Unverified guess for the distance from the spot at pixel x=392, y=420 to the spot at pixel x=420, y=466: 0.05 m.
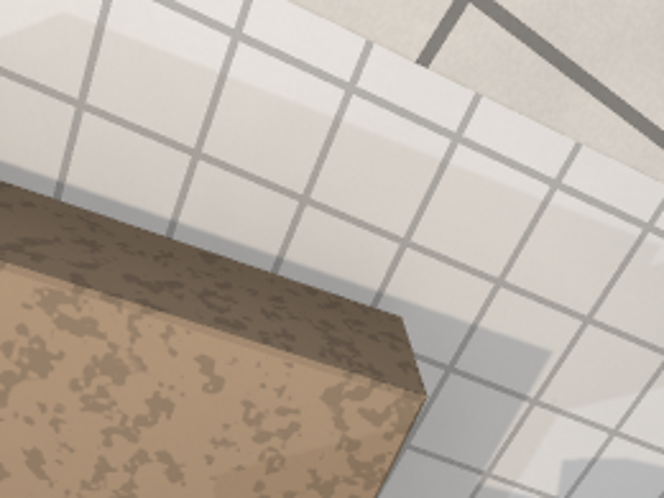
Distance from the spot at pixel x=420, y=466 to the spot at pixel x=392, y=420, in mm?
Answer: 44
